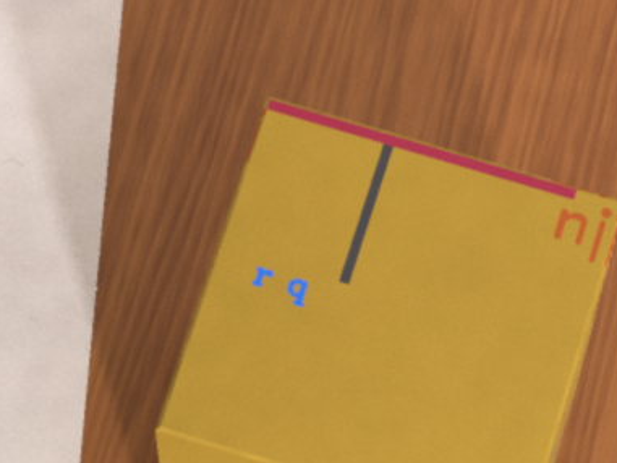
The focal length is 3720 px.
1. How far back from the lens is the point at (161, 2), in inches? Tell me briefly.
Maybe 37.8 inches.
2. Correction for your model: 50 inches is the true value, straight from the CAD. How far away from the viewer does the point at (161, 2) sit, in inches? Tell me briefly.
That's 50 inches.
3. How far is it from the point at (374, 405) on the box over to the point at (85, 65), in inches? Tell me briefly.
I get 12.9 inches.
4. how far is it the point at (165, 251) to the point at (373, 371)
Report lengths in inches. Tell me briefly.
Straight line: 11.1 inches.
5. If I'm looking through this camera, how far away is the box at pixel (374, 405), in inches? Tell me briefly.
It's 38 inches away.
